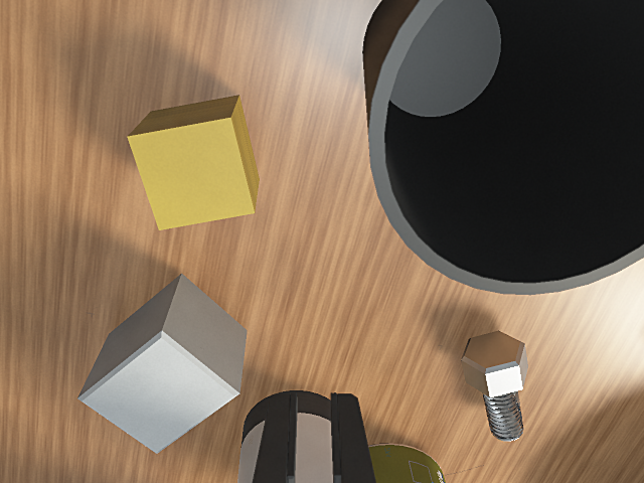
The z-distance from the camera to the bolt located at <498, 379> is 0.238 metres.
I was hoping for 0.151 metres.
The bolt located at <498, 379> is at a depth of 0.238 metres.
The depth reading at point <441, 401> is 0.275 metres.
